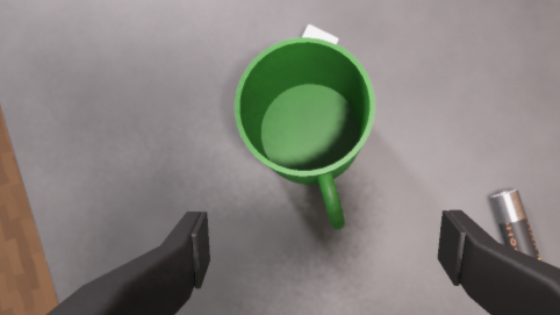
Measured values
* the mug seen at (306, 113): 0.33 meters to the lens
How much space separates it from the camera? 0.33 meters
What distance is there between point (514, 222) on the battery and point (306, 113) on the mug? 0.16 meters
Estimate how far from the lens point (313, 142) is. 0.33 meters
